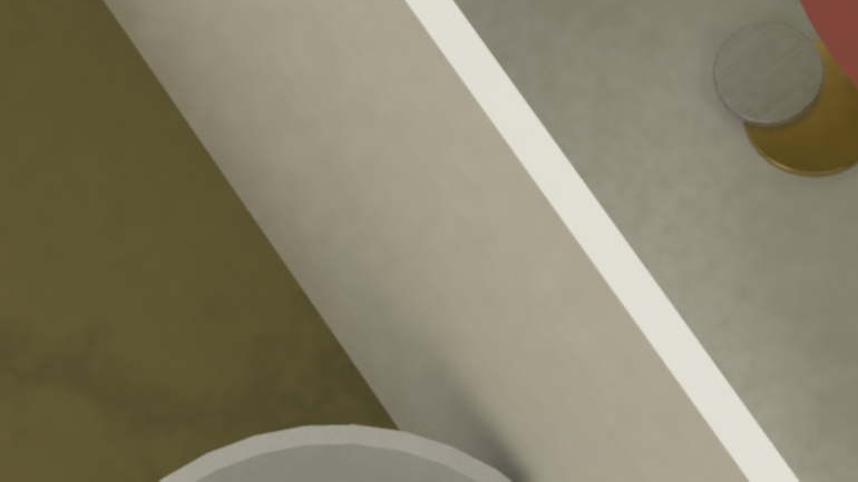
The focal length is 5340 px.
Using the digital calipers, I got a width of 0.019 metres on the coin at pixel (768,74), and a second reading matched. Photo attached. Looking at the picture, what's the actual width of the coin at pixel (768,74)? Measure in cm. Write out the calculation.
True size = 1.9 cm (as stated)
So the width is 1.9 cm.
